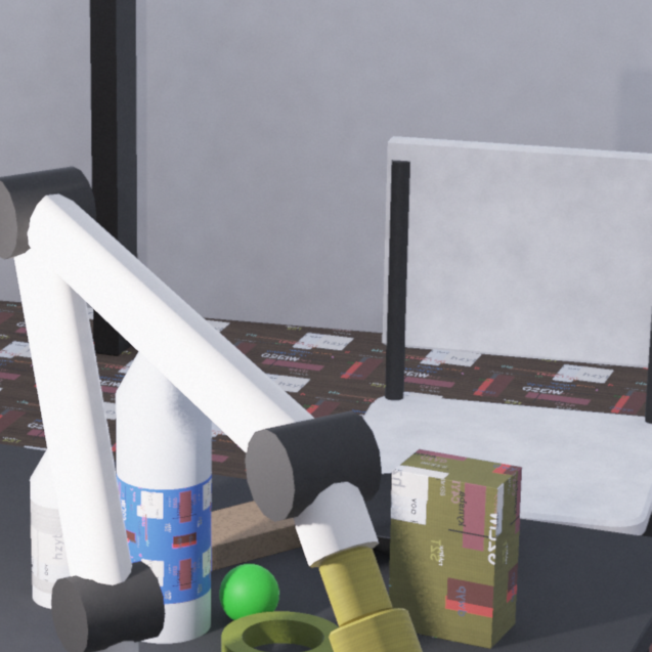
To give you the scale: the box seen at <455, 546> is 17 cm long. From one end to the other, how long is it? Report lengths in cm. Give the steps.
True size ≈ 17.0 cm (from the question)
So the length is 17.0 cm.
